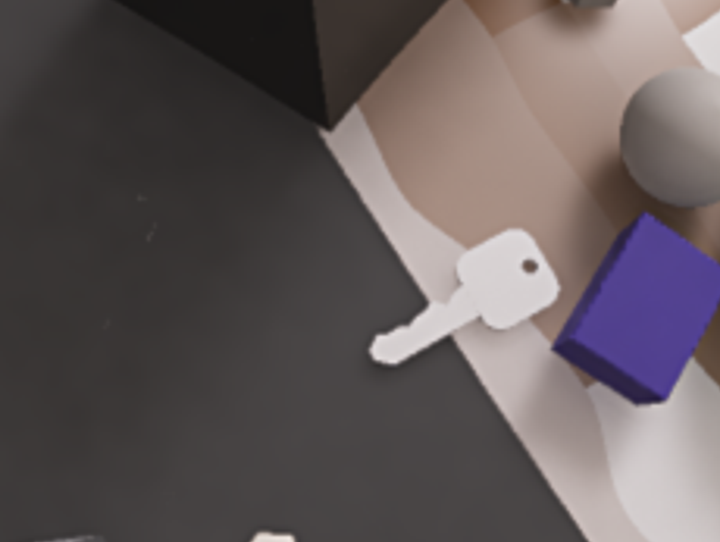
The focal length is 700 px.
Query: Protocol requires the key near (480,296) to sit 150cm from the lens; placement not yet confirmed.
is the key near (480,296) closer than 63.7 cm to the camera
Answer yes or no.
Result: Yes
